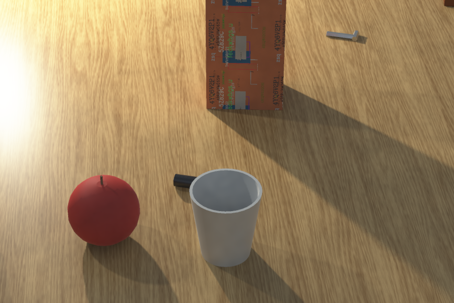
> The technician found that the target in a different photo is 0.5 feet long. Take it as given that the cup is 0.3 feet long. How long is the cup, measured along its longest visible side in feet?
0.3 feet
